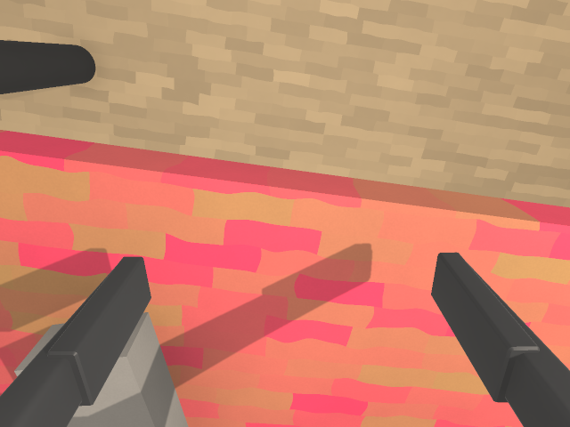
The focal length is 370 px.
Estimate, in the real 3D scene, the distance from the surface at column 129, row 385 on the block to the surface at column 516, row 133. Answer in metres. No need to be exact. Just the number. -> 1.16
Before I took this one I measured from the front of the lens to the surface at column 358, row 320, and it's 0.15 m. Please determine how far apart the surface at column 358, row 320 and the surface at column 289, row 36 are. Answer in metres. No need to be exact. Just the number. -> 0.88
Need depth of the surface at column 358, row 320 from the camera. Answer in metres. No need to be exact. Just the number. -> 0.15
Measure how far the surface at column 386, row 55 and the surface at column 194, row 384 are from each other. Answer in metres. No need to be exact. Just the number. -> 0.93
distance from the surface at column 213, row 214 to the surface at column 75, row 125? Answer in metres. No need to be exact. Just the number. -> 1
